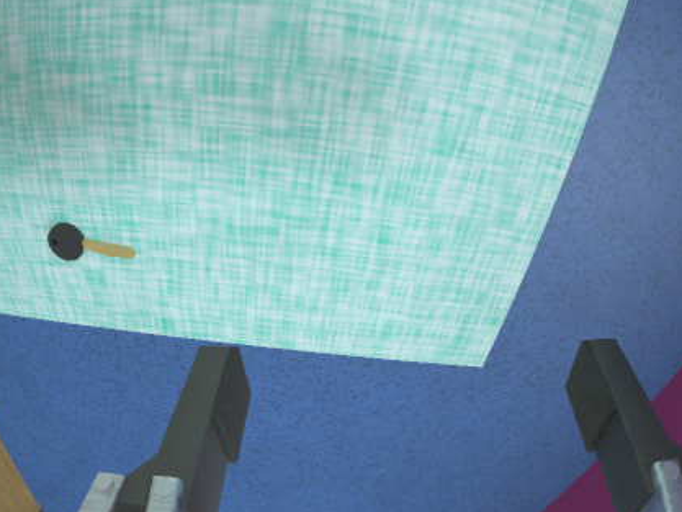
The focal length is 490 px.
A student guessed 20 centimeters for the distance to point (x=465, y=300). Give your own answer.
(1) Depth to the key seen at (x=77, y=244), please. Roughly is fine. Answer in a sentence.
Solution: The depth of the key seen at (x=77, y=244) is 23 centimeters.
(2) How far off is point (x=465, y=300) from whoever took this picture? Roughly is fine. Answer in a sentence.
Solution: The z-distance from the camera to point (x=465, y=300) is 25 centimeters.
